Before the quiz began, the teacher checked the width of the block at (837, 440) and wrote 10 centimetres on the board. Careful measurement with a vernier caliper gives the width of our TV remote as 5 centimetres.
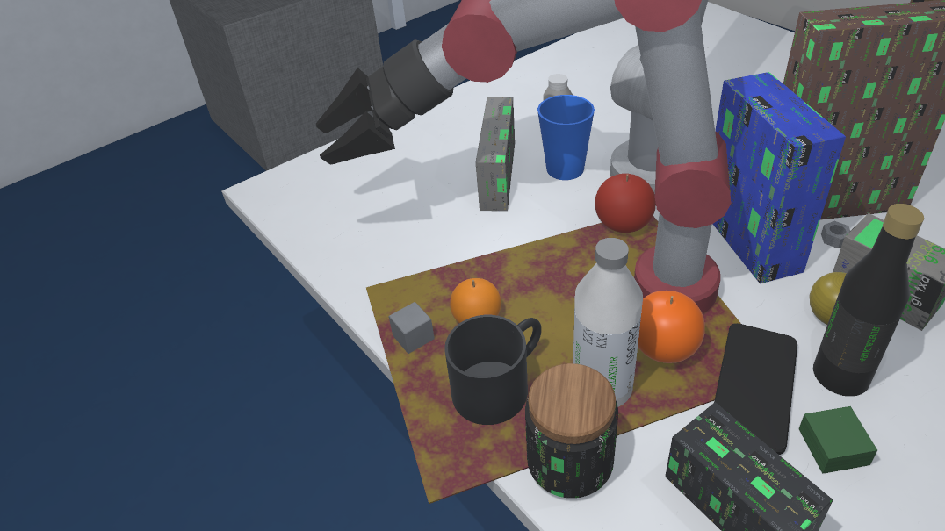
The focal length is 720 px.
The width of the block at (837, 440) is 10 centimetres.
